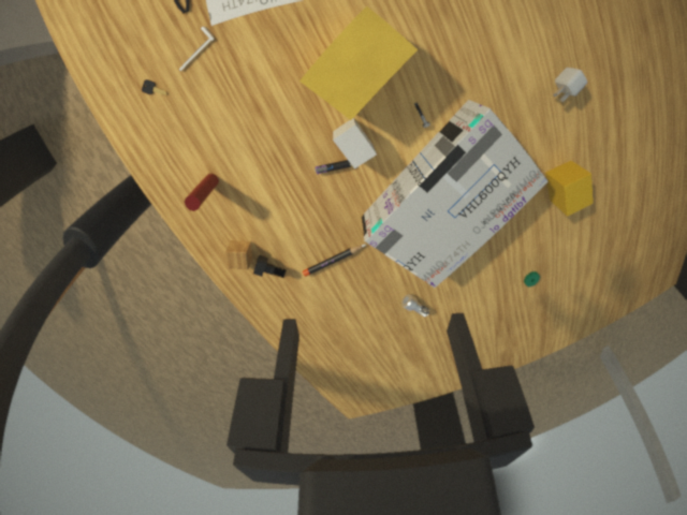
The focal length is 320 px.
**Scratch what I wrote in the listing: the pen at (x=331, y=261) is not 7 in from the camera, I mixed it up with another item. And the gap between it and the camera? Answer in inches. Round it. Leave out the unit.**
18

